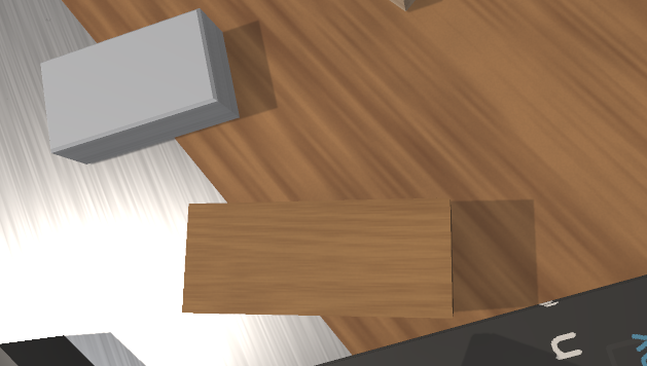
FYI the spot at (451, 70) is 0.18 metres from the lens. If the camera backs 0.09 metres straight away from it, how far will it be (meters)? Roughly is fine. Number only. 0.27
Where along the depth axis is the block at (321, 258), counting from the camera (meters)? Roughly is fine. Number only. 0.15
